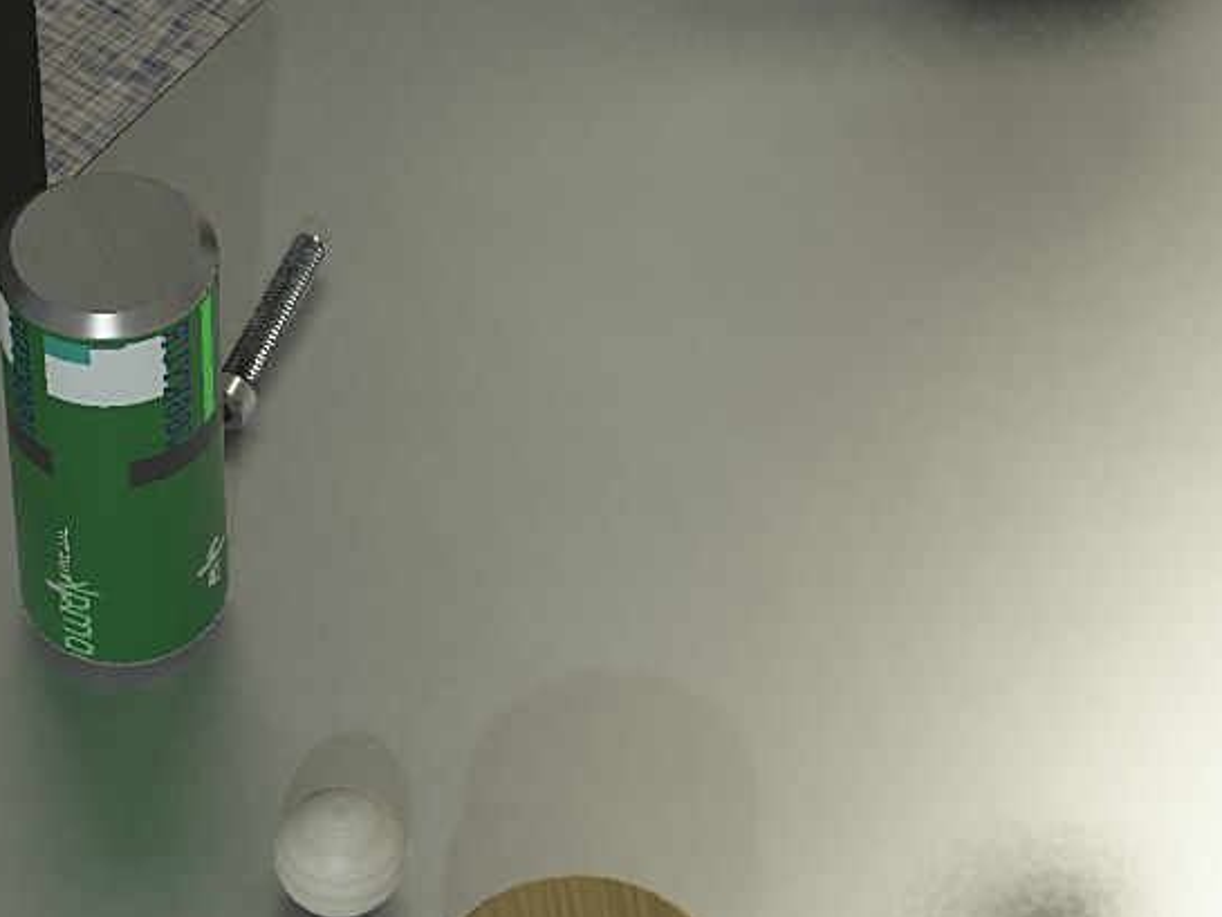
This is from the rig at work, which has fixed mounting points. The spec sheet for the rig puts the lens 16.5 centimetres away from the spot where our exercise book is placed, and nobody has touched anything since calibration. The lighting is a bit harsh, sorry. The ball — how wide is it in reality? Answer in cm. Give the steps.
Distance ≈ 117.3 cm
Opposite edges: (281, 880), (398, 822)
Size in the image = √((398 − 281)² + (880 − 822)²) = 131 px
Focal length ≈ 4870 px
True size = distance × size in the image / focal length = 117.3 × 131 / 4870 = 3.2 cm
